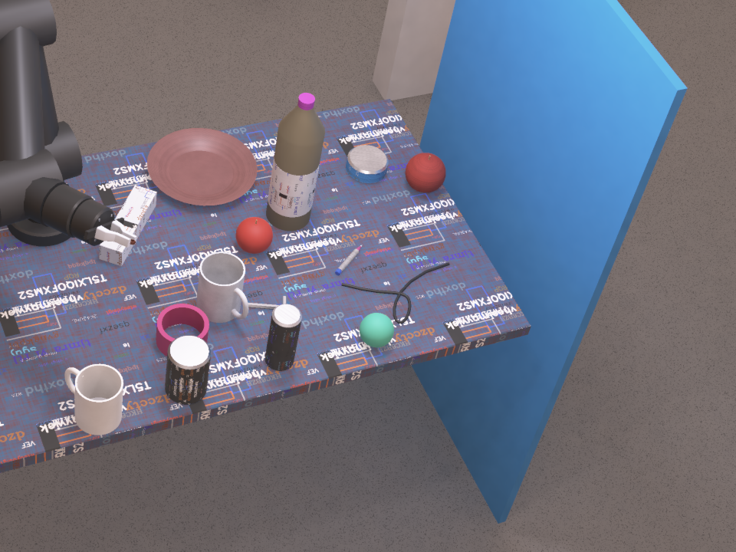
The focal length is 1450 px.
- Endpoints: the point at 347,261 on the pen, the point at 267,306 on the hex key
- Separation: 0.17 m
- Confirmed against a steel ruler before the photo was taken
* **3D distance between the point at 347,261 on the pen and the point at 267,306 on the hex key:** 0.17 m.
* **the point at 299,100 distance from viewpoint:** 2.25 m.
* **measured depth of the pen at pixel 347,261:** 2.39 m.
